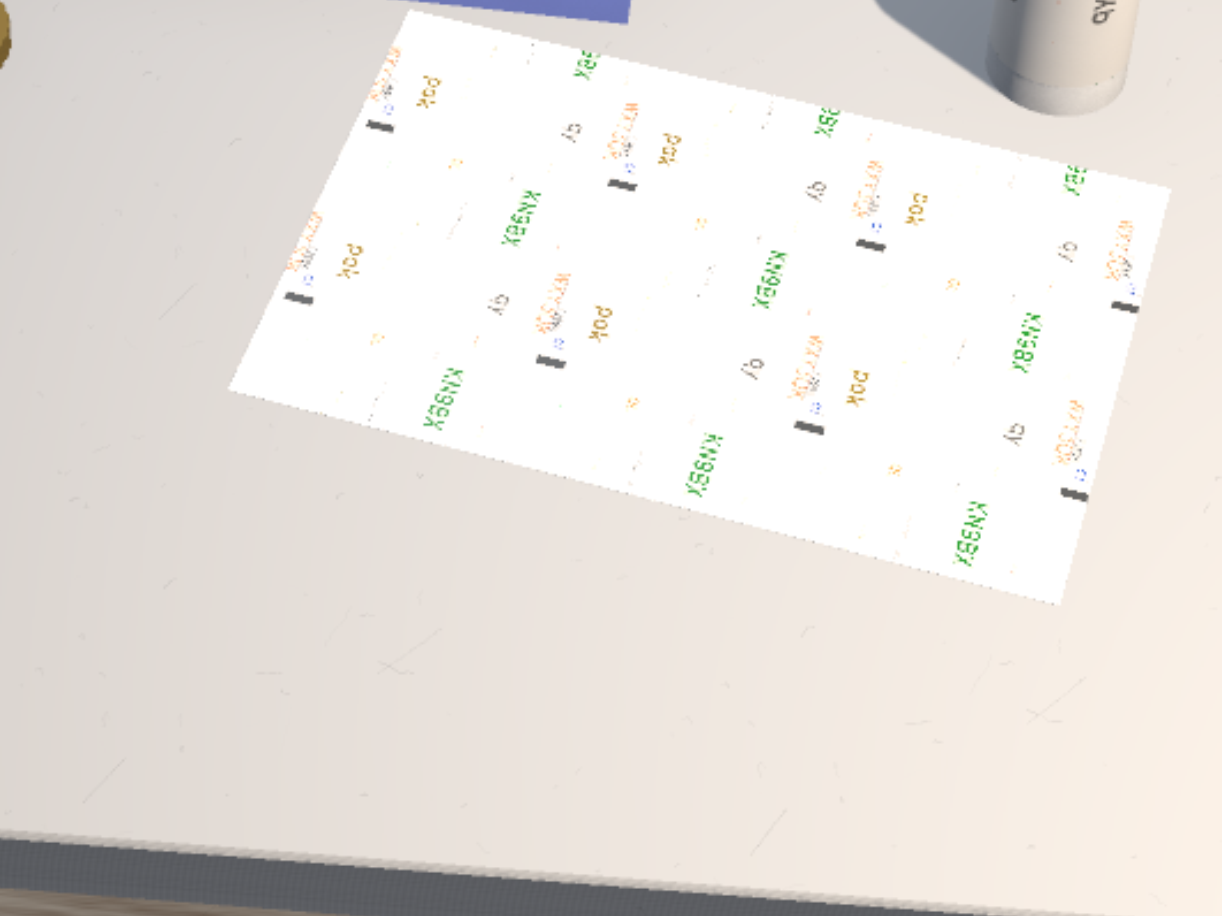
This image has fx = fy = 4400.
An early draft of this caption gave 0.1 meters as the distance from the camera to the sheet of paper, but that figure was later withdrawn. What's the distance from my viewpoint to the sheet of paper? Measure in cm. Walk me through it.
Real size ≈ 29.6 cm
Endpoints: (323, 192), (1114, 397)
Size in pixels = √((1114 − 323)² + (397 − 192)²) = 817 px
Depth = focal length × real size / size in pixels = 4400 × 29.6 / 817 = 159.4 cm
